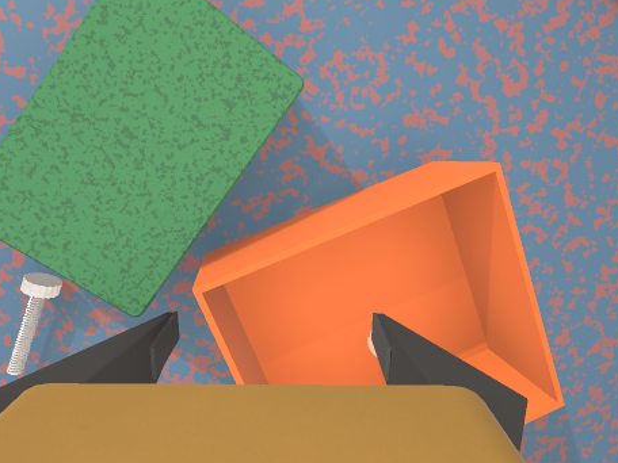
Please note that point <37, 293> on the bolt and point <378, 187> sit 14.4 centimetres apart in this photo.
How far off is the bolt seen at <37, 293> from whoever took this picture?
Approx. 15.4 centimetres
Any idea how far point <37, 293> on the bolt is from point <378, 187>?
14.4 centimetres
